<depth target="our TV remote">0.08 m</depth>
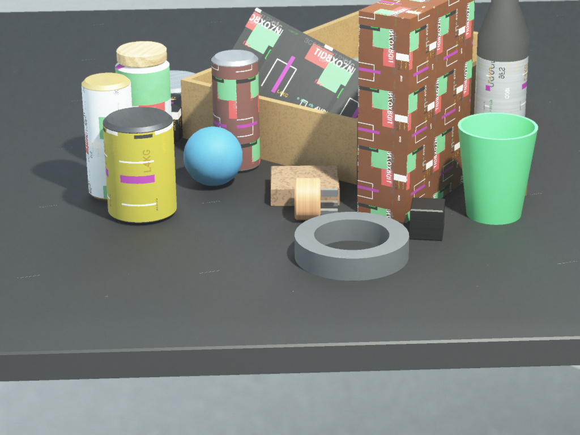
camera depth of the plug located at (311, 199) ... 1.58 m
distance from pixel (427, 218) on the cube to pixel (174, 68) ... 0.66 m
